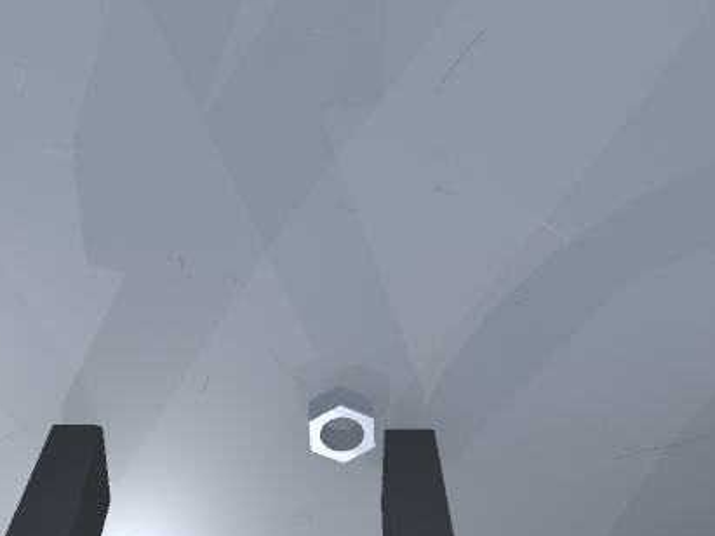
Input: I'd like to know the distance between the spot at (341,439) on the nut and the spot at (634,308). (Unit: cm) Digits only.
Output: 4.8
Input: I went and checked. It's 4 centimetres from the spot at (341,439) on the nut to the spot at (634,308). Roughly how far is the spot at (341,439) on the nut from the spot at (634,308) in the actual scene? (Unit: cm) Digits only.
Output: 4
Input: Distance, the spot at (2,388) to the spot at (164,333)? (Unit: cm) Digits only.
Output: 2.2
